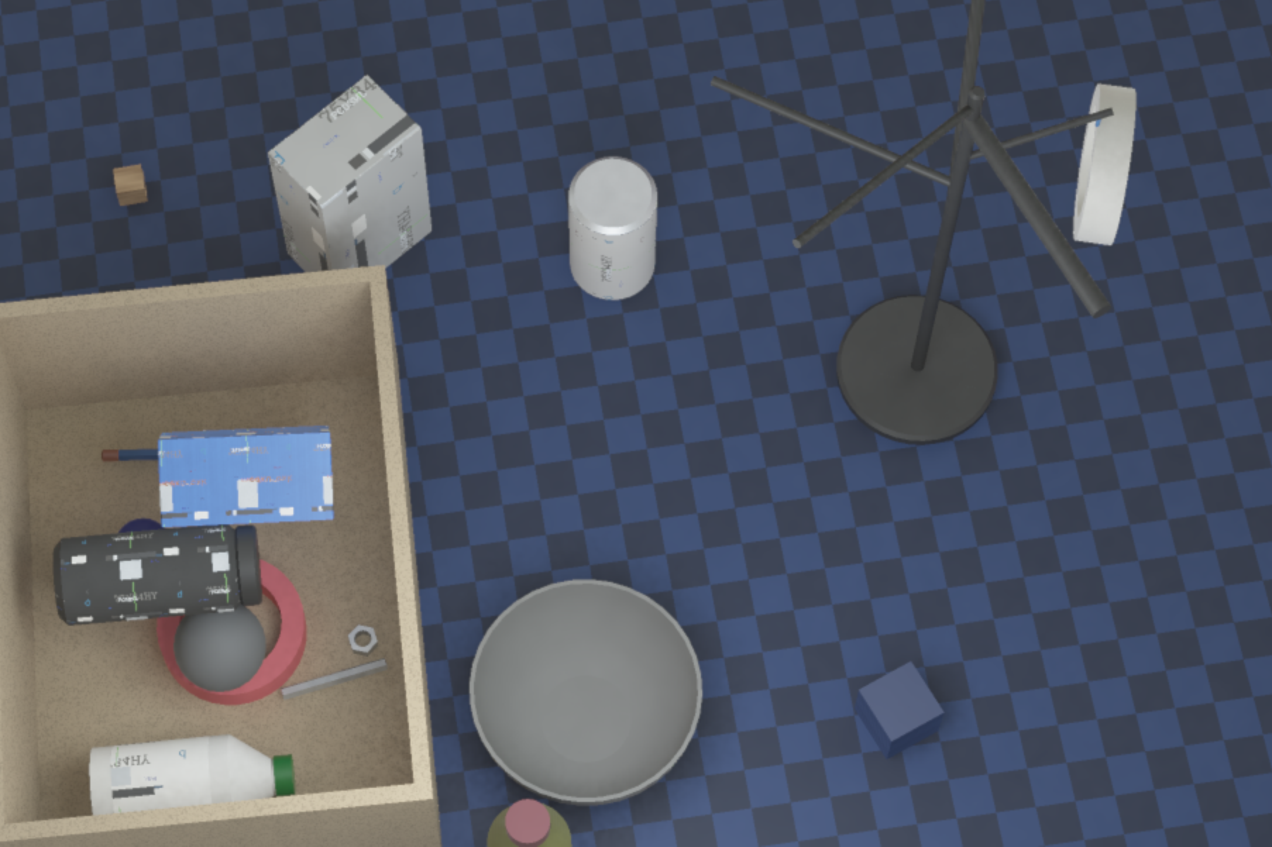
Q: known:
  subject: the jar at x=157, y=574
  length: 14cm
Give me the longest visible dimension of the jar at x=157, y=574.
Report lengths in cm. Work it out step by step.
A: Real size ≈ 14.0 cm (given)
Answer: 14.0 cm
